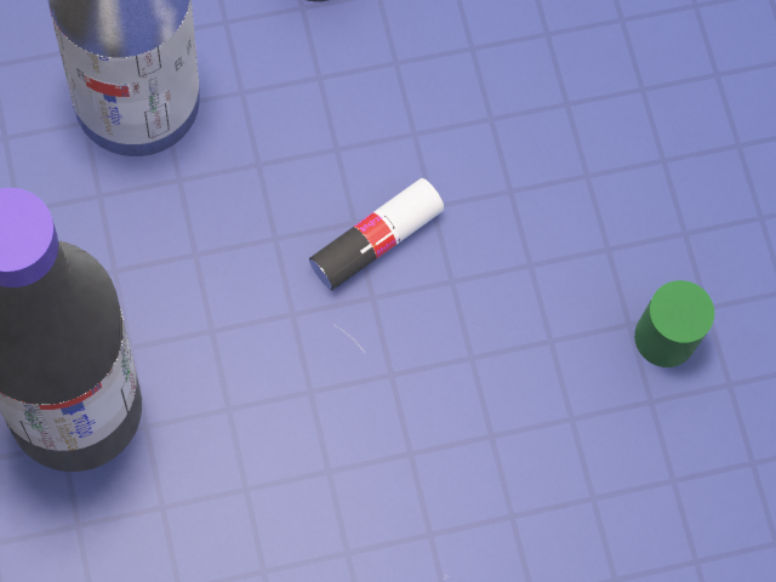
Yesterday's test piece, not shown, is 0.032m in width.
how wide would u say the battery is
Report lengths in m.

Around 0.017m, I'd say.

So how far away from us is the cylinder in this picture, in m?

0.868m.

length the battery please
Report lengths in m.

It's 0.067m long.

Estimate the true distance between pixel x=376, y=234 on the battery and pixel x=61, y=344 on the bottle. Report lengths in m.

Around 0.211m, point to point.

